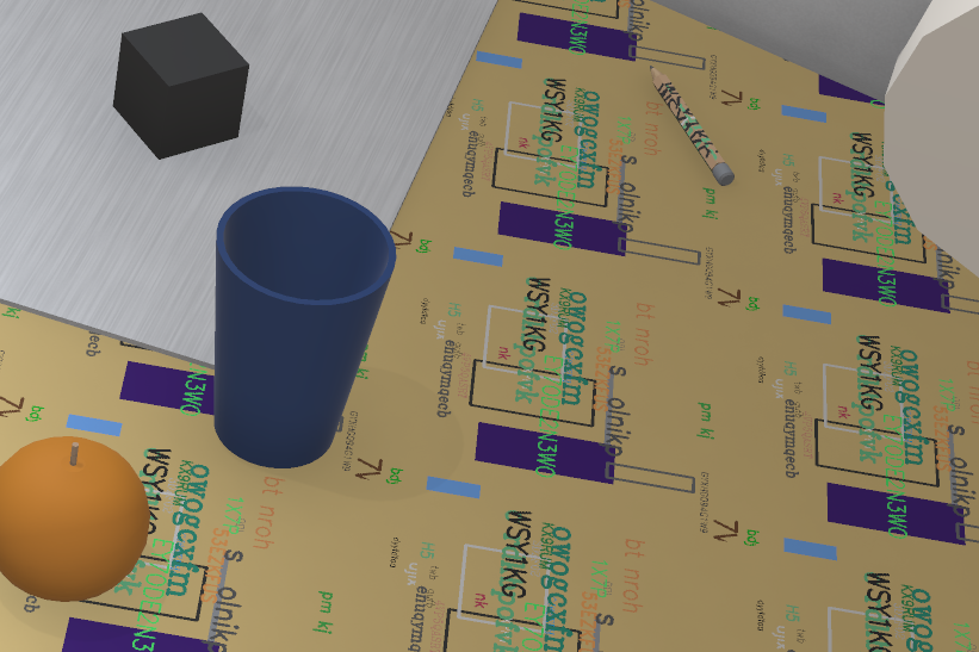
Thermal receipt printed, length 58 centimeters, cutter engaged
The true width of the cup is 6 centimeters.
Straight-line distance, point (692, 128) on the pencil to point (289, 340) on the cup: 34 centimeters.
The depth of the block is 147 centimeters.
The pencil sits 157 centimeters from the camera.
